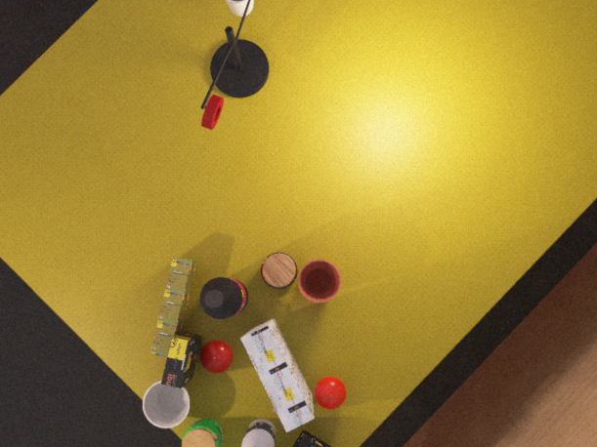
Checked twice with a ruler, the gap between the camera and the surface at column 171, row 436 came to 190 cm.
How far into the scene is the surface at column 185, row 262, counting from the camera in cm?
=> 122
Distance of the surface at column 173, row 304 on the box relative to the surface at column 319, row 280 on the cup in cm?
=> 24
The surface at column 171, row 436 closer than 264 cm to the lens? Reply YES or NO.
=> YES
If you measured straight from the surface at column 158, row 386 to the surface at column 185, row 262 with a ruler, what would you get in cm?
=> 20
